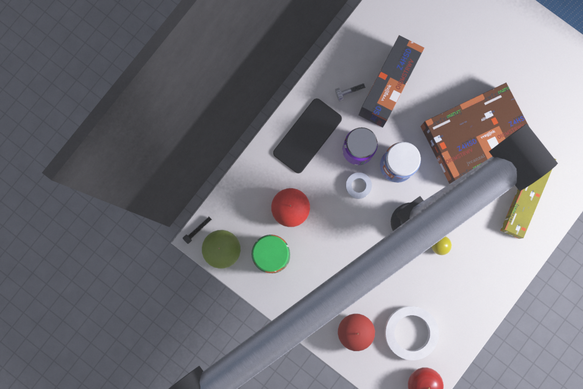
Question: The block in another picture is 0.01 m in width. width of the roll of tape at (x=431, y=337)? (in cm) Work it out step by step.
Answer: Depth ~ 165.0 cm
Edges: (392, 313), (431, 352)
Size in the image = sqrt((431 - 392)**2 + (352 - 313)**2) = 55 px
Focal length ~ 780 px
True size = depth * size in the image / focal length = 165.0 * 55 / 780 = 11.6 cm
